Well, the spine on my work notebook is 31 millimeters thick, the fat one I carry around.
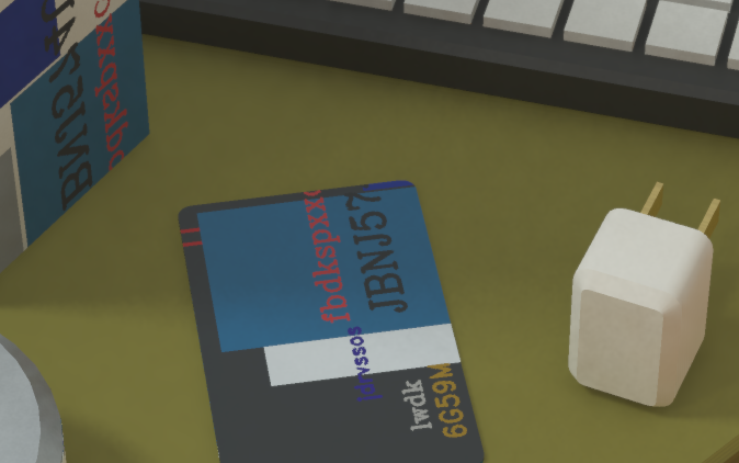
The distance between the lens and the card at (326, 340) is 639 millimeters.
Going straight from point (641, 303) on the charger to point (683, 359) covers 23 millimeters.
